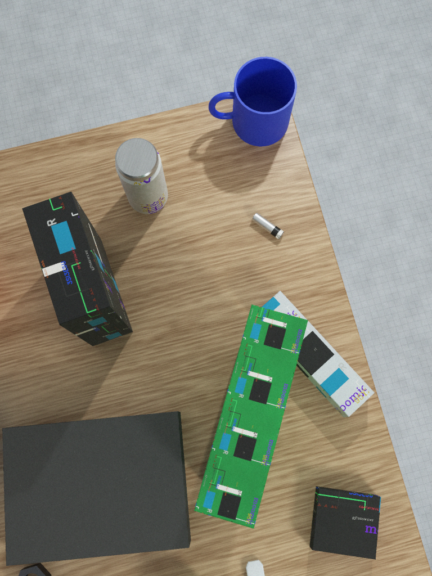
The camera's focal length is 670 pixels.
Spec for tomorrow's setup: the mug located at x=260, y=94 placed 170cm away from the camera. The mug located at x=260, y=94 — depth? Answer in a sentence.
The z-distance from the camera to the mug located at x=260, y=94 is 103.6cm.

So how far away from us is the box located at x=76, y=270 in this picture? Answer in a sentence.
The scene depth at the box located at x=76, y=270 is 76.8cm.

